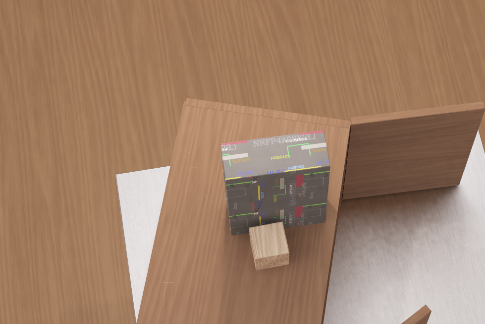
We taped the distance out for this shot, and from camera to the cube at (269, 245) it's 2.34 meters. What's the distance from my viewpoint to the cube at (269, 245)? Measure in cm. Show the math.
Distance from the camera ≈ 234.0 cm (given)
Answer: 234.0 cm
